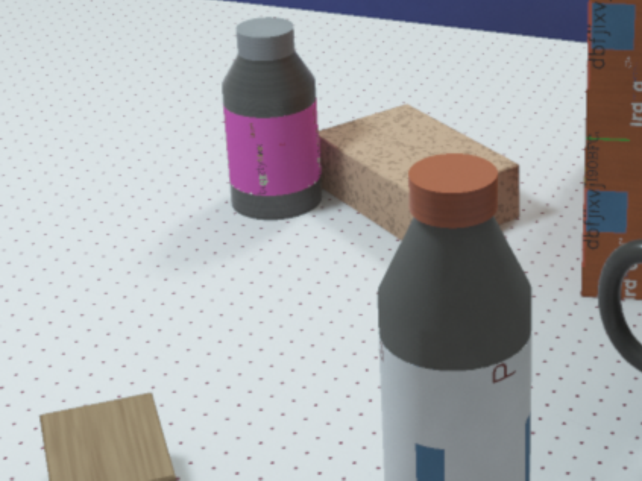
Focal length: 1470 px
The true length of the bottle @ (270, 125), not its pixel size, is 0.107 meters.
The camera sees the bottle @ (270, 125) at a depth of 0.758 meters.
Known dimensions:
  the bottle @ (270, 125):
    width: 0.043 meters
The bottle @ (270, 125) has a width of 0.043 meters.
